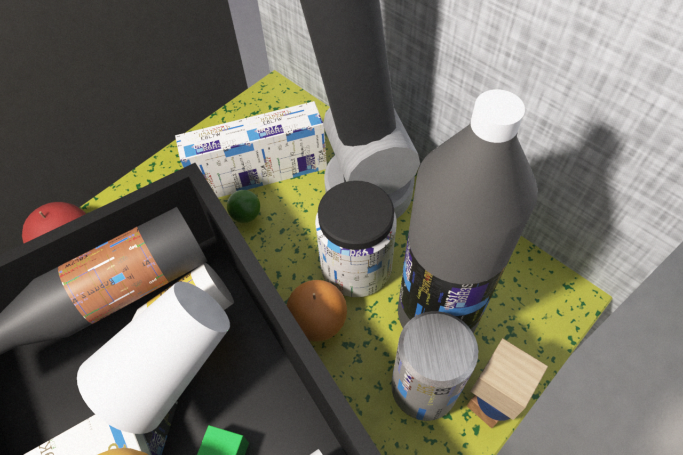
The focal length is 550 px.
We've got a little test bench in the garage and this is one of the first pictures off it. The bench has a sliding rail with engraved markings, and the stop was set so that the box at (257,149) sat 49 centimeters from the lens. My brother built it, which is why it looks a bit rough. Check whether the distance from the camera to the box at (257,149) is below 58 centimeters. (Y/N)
Y

